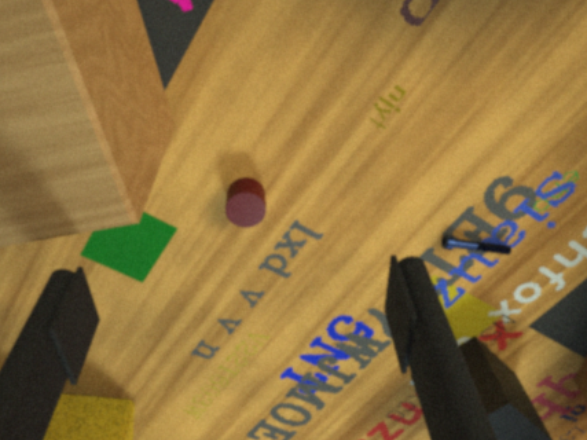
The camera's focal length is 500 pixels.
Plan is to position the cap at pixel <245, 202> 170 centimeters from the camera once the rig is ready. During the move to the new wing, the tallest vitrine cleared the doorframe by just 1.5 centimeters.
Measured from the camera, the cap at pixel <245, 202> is 18 centimeters away.
